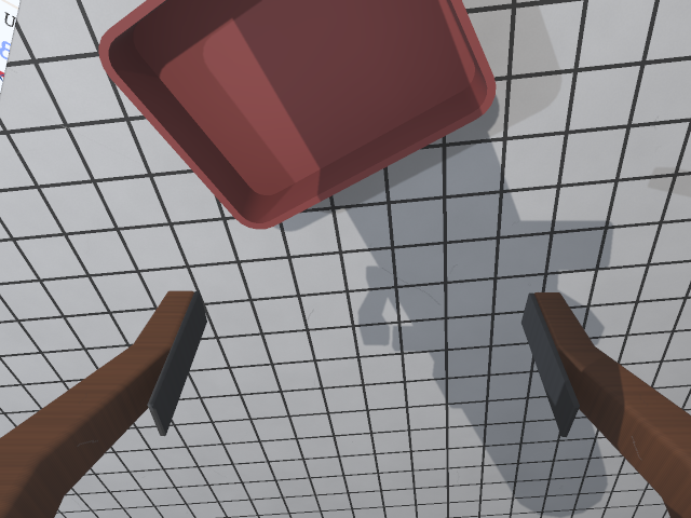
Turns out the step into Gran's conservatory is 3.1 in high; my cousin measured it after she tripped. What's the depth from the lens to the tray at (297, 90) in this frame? 8.9 in
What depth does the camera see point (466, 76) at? 8.7 in
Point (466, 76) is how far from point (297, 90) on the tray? 3 in
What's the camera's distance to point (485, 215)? 10.6 in
